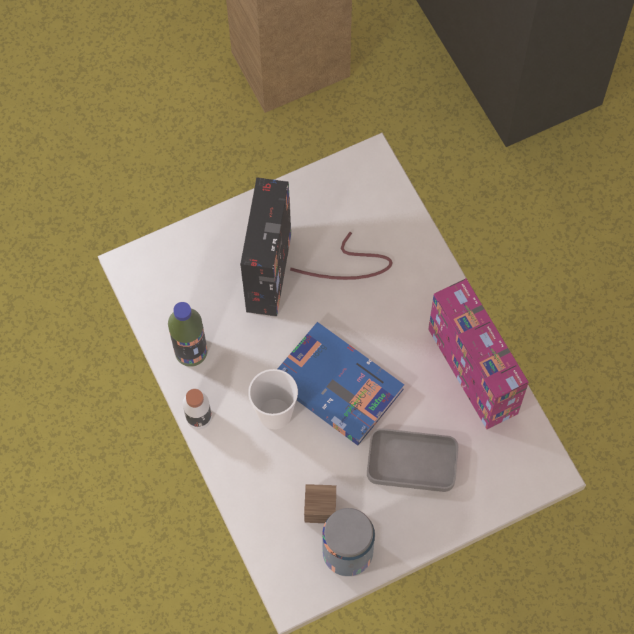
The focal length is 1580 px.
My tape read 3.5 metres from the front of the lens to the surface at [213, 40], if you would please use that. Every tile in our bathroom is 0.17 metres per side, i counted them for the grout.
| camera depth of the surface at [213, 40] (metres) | 3.5 |
